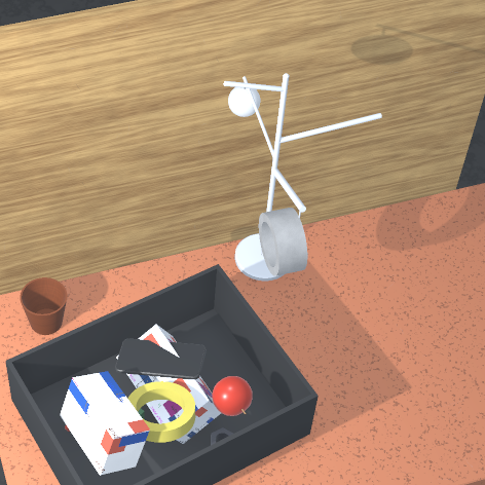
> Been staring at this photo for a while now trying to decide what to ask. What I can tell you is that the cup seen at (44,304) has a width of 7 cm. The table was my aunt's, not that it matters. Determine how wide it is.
7 cm
